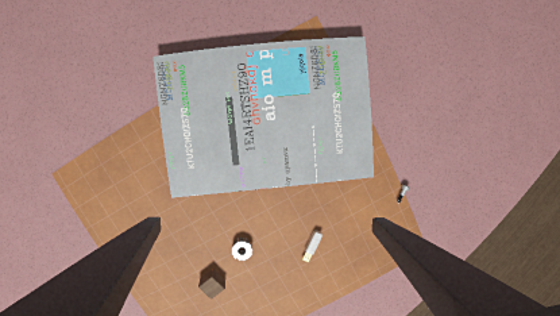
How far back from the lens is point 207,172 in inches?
17.6 inches
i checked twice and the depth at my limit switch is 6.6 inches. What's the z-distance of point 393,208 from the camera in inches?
19.8 inches
